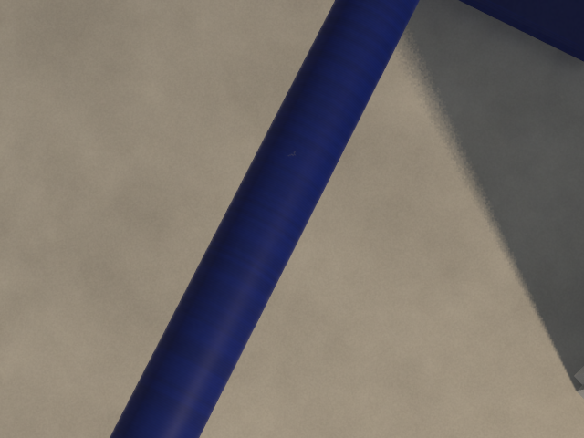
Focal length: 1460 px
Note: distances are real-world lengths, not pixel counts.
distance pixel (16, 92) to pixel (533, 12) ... 20.9 centimeters
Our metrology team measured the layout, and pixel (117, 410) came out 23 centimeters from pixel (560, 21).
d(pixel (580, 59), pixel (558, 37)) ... 1.5 centimeters
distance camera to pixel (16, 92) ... 57.3 centimeters
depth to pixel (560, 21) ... 57.7 centimeters
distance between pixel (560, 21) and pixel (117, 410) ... 23 centimeters
